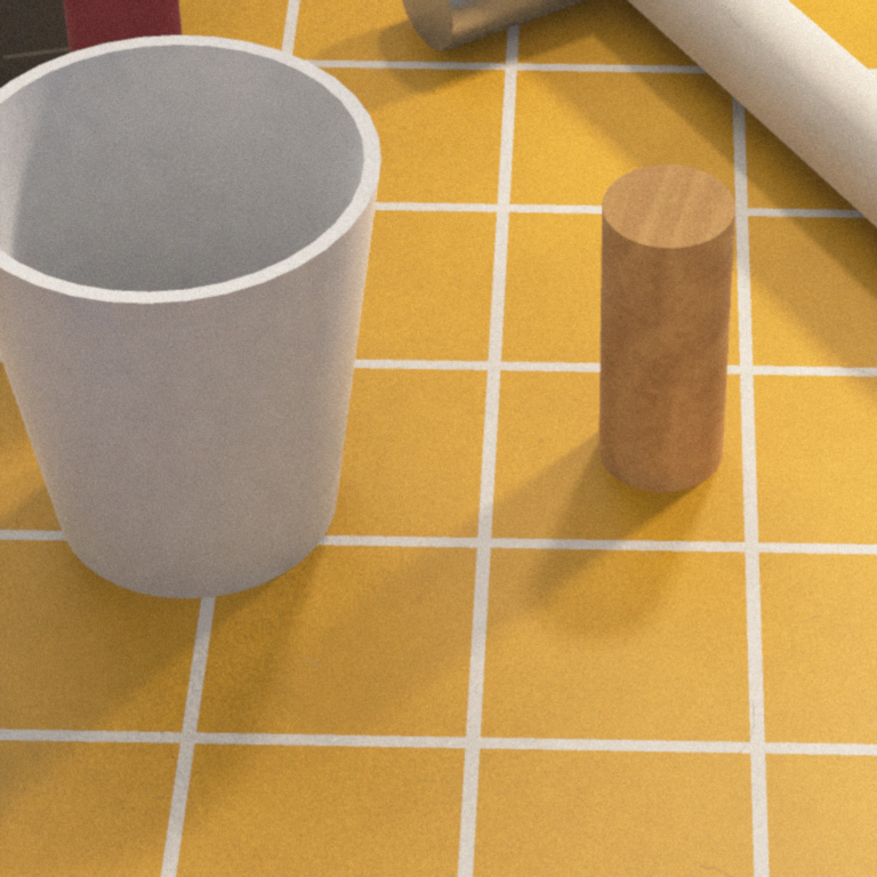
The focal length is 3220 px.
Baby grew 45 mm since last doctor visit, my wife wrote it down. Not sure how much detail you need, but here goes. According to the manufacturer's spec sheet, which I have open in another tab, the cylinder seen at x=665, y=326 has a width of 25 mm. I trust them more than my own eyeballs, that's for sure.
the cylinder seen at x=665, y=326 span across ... 25 mm.
